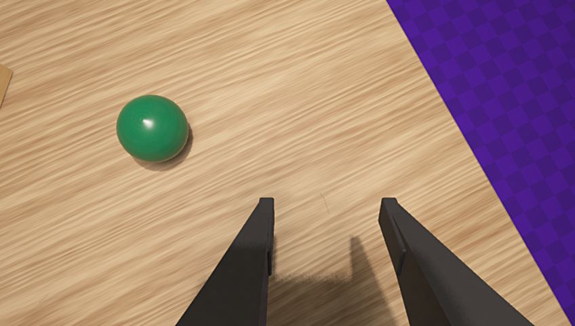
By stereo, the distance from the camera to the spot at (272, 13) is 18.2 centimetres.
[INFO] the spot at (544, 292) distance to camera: 16.8 centimetres
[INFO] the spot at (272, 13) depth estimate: 18.2 centimetres
